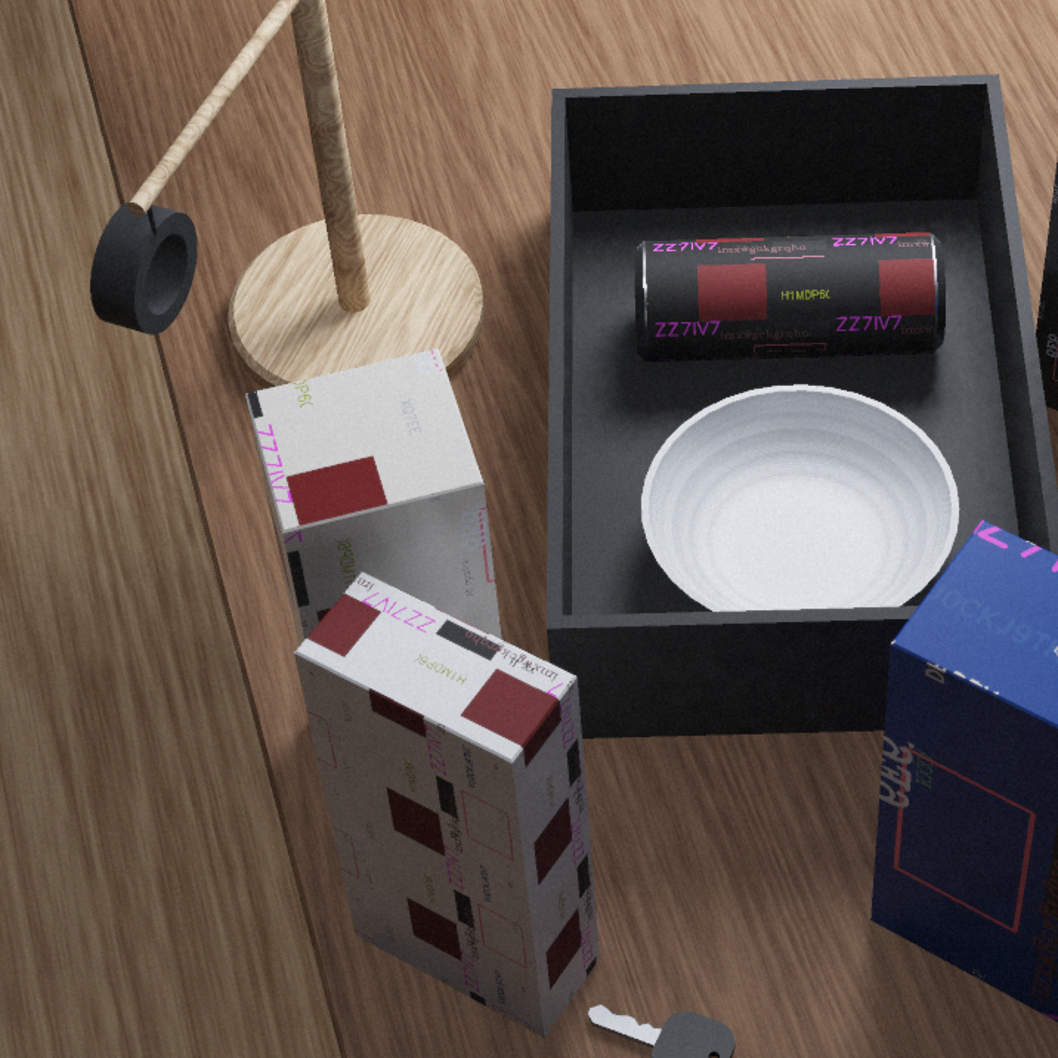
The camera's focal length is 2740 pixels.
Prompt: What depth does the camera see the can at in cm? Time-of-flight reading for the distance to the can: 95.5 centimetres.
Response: The stated value is 95.5 centimetres.

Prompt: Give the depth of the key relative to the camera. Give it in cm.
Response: The depth is 81.7 centimetres.

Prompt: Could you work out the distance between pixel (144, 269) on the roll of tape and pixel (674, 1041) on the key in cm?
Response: I get 28.1 centimetres.

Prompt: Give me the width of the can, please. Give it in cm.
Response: 4.2 centimetres wide.

